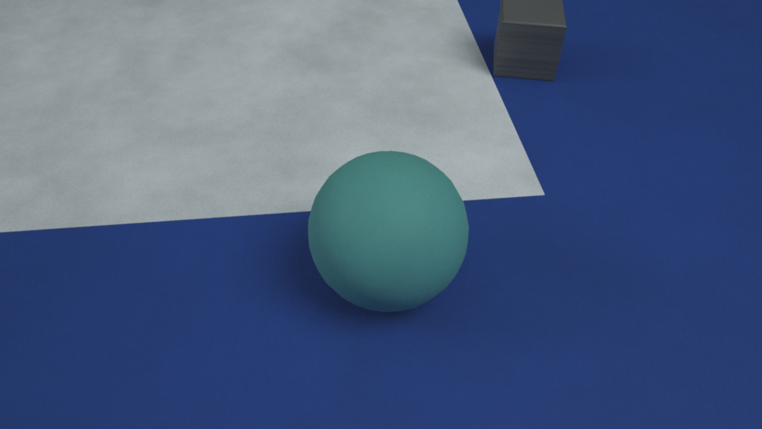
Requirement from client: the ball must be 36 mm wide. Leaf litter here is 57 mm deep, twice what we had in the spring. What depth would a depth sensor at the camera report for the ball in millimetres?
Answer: 195 mm
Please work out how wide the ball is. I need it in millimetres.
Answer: 54 mm
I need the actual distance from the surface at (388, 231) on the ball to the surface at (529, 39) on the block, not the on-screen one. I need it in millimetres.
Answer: 186 mm
